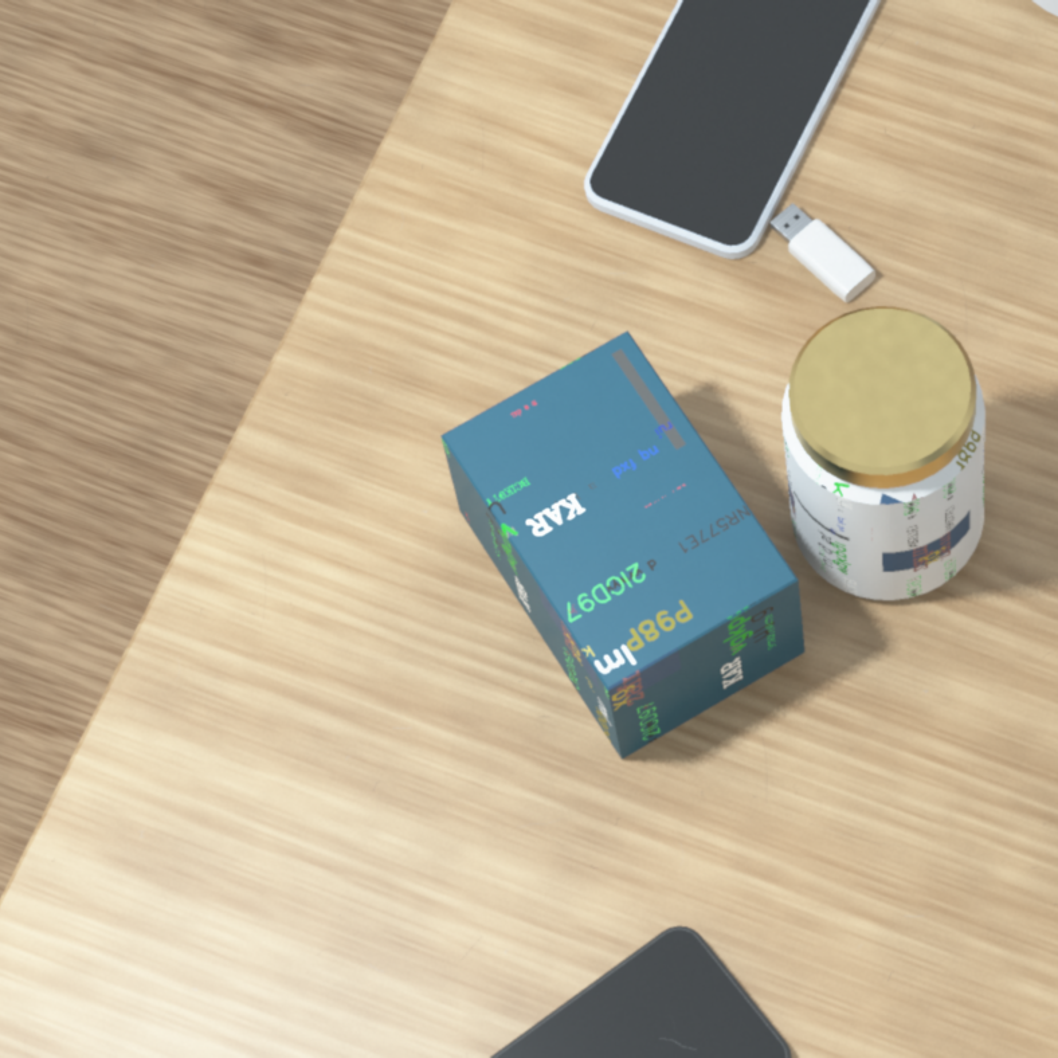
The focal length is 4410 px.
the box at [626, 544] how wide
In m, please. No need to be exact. About 0.1 m.
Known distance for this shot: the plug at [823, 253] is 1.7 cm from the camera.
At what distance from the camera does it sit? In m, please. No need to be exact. 1.7 cm can't be right. It looks like about 1.7 m.
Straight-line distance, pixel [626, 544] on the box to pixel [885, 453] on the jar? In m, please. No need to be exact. About 0.1 m.
